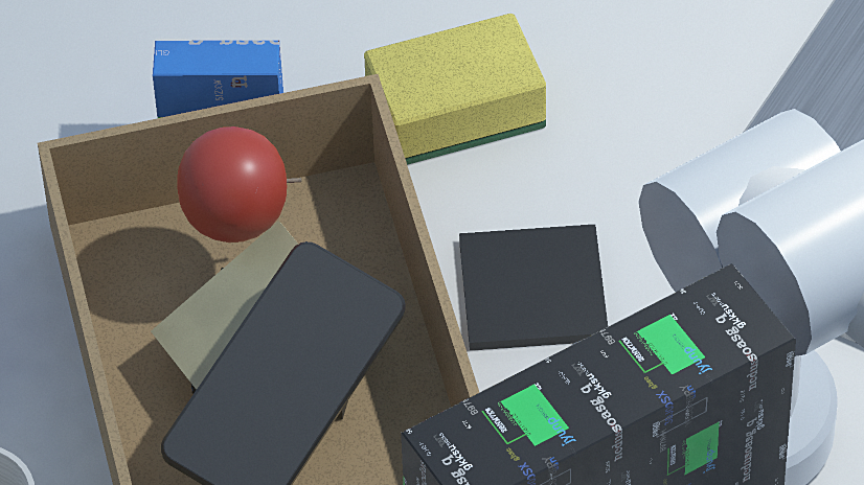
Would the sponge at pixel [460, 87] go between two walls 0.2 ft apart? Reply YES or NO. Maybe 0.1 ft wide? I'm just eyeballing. NO.
